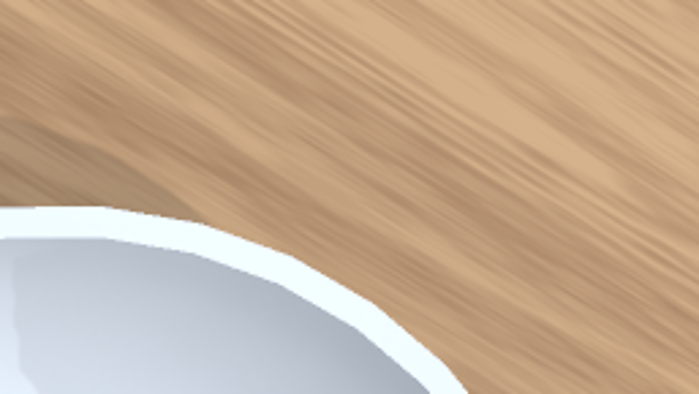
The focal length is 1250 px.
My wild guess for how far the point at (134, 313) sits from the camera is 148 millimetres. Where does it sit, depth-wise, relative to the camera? Approx. 135 millimetres.
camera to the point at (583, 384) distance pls Approx. 159 millimetres.
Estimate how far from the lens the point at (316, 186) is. Approx. 150 millimetres.
